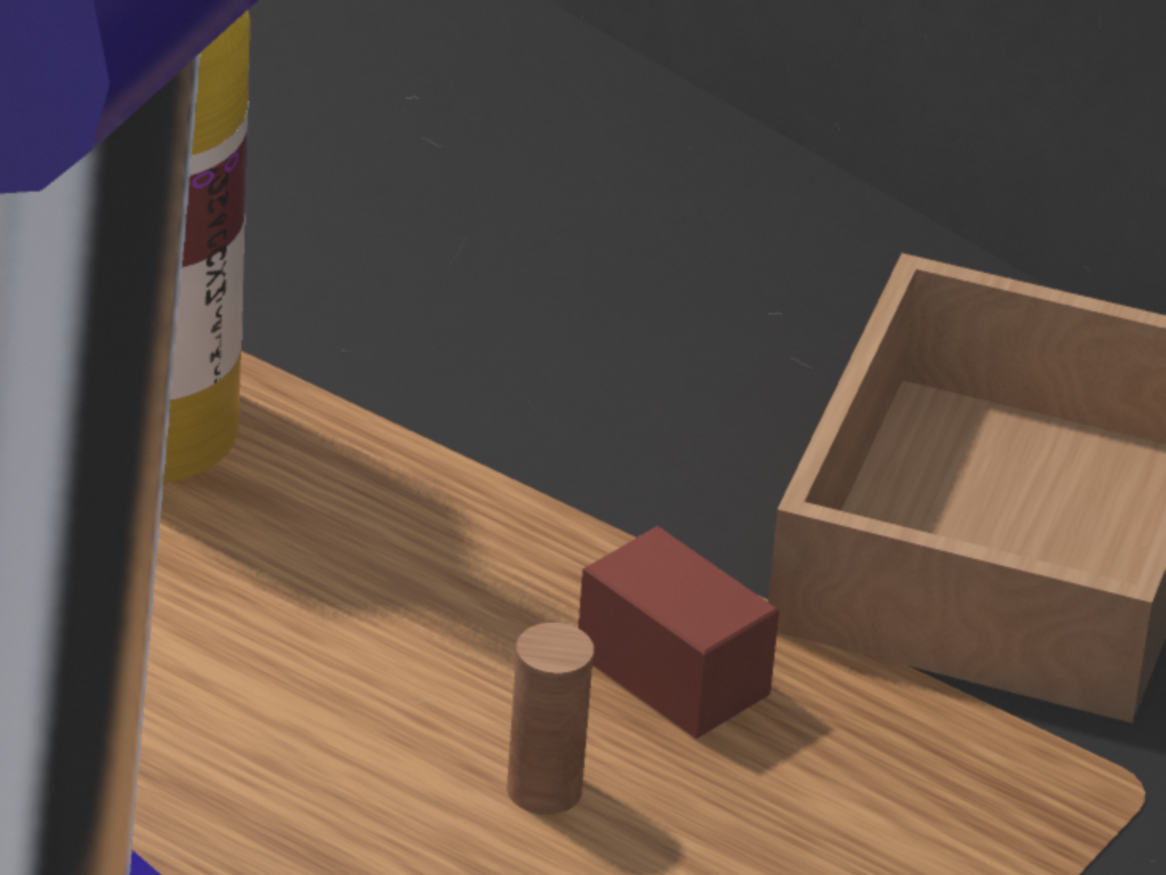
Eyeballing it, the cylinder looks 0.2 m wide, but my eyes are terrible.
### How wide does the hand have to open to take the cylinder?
Roughly 0.03 m.

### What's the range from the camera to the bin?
It's roughly 2.15 m from the lens.

